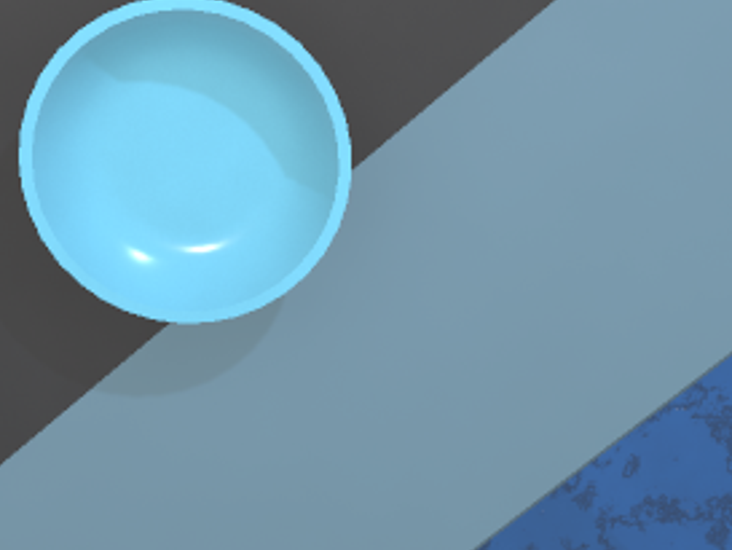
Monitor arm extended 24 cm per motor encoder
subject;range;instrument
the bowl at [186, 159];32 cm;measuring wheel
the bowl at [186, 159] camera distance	32 cm
